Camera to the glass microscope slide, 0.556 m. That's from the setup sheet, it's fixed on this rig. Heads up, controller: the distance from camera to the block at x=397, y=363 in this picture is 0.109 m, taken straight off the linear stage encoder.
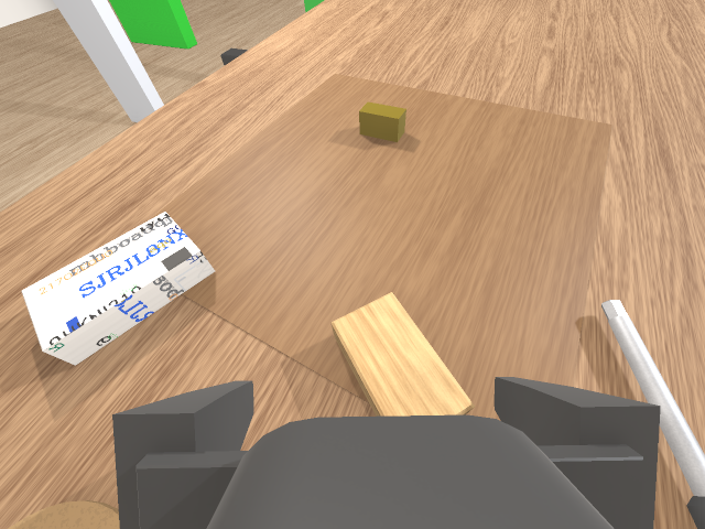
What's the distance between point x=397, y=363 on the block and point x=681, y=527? 0.095 m
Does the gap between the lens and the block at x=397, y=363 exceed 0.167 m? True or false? false
